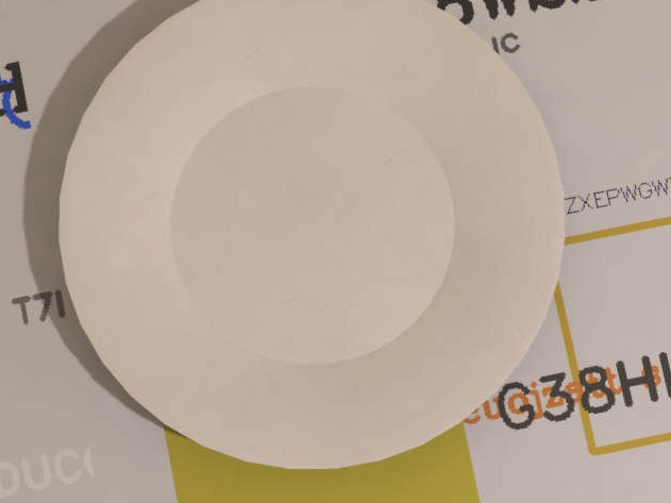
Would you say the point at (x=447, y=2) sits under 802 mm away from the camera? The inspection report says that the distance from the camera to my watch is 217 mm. no
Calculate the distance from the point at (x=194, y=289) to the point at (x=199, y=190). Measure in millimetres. around 39 mm
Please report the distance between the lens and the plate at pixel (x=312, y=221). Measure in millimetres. around 924 mm
